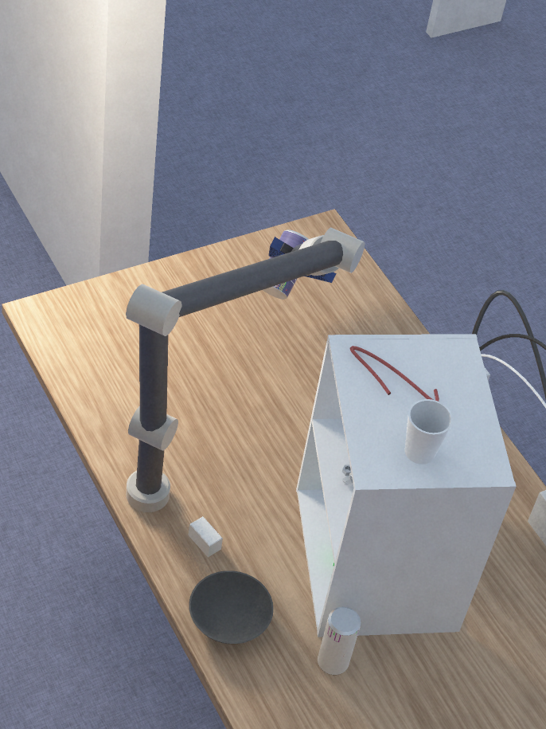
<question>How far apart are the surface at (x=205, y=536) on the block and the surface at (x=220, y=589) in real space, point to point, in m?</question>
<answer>My estimate is 0.1 m.</answer>
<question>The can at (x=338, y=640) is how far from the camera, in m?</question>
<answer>That's 2.37 m.</answer>
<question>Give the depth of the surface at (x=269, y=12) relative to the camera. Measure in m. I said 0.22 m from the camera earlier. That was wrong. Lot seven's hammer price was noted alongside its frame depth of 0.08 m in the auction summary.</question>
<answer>About 5.01 m from the camera.</answer>
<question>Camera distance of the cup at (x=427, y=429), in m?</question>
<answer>The camera is 2.25 m from the cup at (x=427, y=429).</answer>
